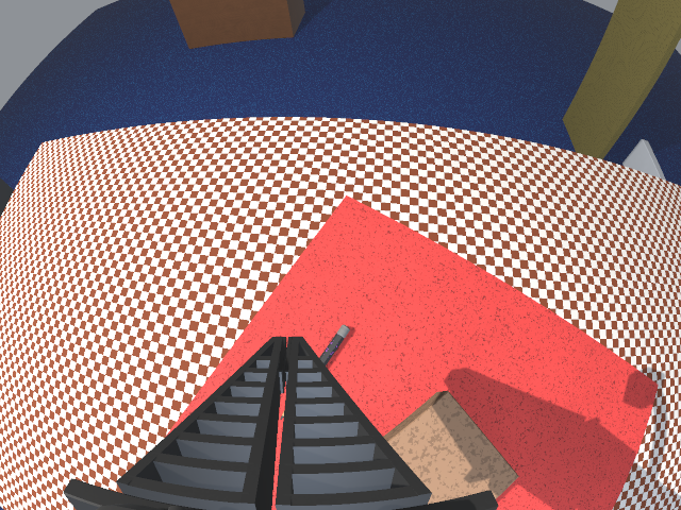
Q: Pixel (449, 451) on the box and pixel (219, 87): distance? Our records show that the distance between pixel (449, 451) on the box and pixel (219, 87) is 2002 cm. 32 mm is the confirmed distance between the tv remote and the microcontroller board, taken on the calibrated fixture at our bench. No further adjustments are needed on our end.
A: I think there's been a mix-up: it looks like 2002 mm, not 2002 cm.
